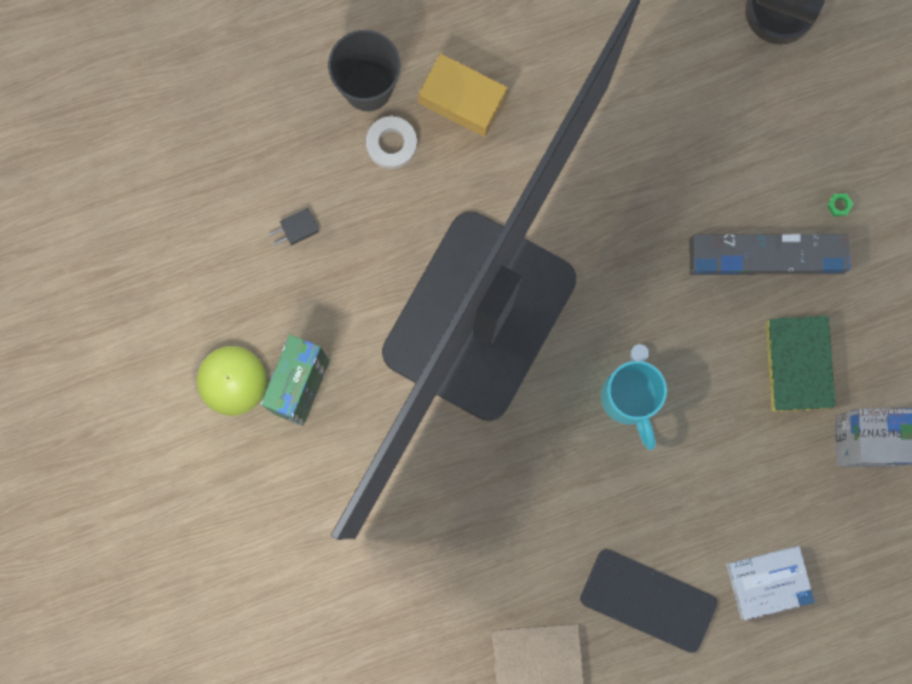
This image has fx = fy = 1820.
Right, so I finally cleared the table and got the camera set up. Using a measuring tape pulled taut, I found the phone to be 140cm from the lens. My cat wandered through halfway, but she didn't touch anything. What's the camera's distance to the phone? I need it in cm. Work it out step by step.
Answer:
Distance from the camera = 140.0 cm (as stated)
So the depth is 140.0 cm.
